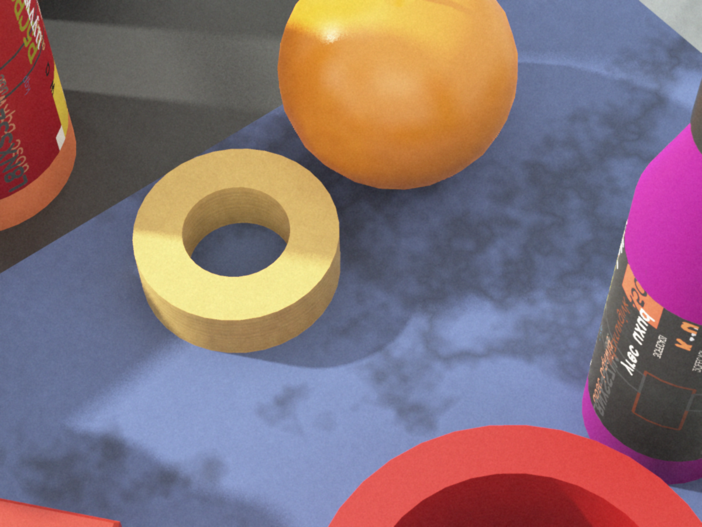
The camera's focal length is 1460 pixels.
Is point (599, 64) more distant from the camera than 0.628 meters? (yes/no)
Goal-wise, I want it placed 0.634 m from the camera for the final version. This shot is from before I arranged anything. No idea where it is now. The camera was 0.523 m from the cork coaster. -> no
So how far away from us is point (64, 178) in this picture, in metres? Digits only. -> 0.463
